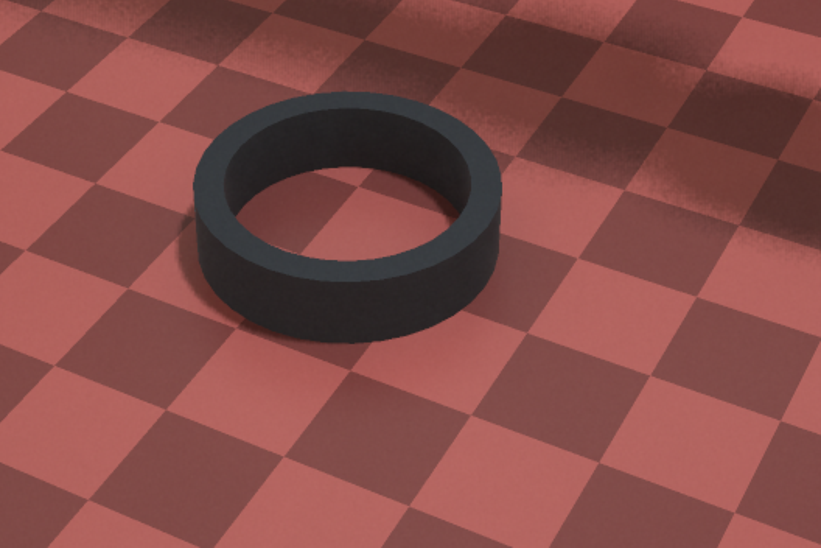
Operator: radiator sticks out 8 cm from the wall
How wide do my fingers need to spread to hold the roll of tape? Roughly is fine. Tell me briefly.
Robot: I'd put it at 9 cm.
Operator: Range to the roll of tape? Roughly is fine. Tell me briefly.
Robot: 54 cm or so.
